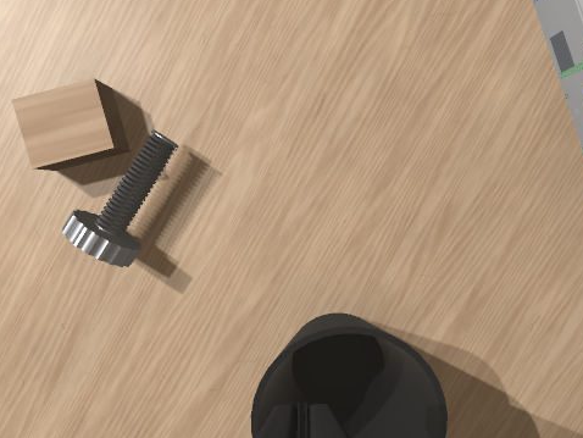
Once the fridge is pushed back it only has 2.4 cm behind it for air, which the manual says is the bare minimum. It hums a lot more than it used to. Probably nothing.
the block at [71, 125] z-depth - 26.1 cm
